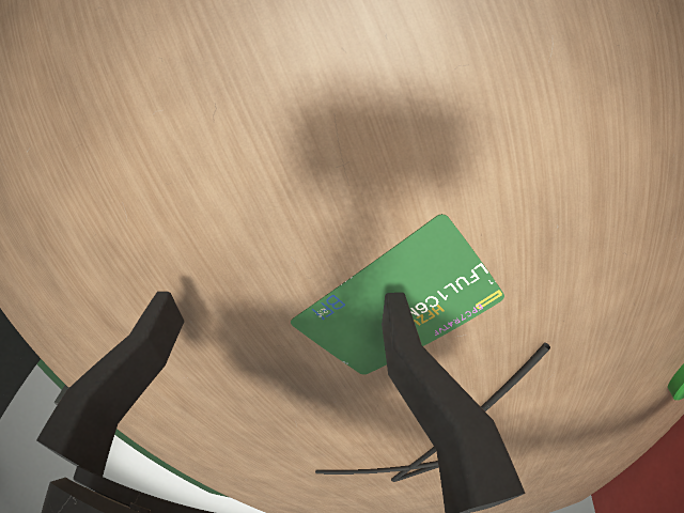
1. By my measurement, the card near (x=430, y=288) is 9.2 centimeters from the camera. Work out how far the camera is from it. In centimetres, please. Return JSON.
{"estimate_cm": 9.2}
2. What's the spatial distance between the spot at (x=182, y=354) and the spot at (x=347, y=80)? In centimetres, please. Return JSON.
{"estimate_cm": 13.5}
